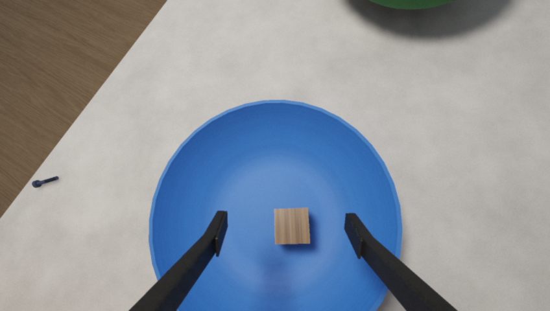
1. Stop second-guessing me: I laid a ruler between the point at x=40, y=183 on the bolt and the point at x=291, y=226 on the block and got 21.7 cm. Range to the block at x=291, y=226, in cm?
Approximately 16.9 cm
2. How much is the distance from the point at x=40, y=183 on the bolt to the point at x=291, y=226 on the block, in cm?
21.7 cm
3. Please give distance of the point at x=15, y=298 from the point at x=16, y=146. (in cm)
Approximately 110 cm
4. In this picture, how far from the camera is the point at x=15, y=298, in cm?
Approximately 20.4 cm
